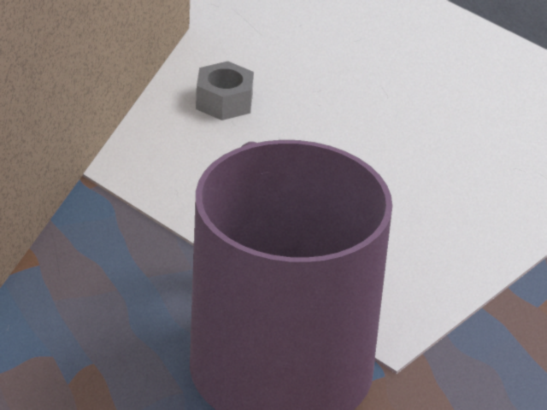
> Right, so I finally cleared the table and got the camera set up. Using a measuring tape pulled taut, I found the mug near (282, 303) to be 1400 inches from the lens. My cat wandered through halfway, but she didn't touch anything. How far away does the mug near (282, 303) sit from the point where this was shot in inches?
About 33.4 inches, going by the photo. Is 1400 inches a typo?
